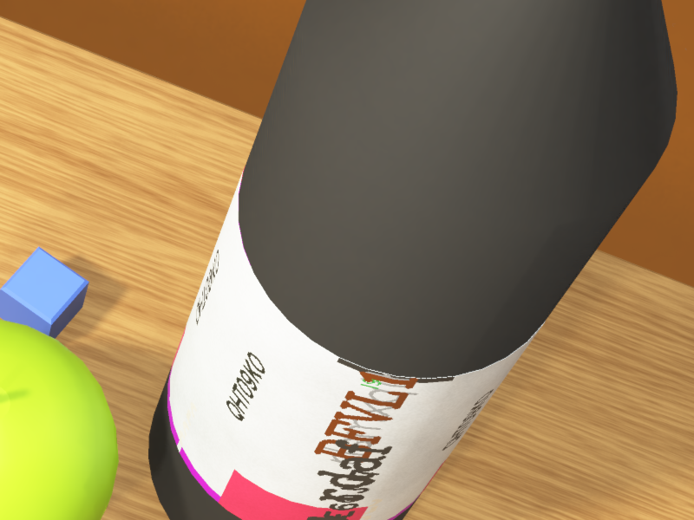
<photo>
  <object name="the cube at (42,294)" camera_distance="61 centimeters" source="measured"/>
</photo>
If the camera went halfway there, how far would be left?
30.5 centimeters
